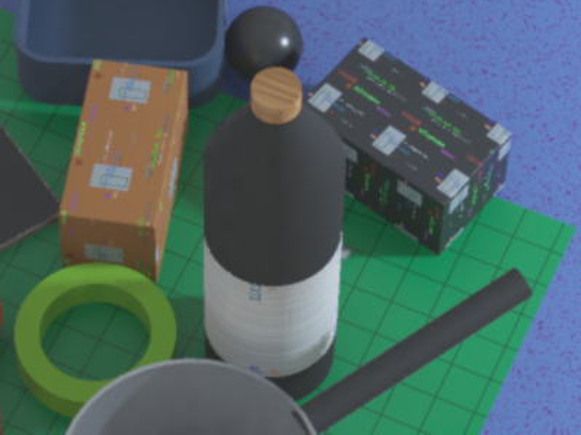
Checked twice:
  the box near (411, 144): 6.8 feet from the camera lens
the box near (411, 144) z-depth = 6.8 feet
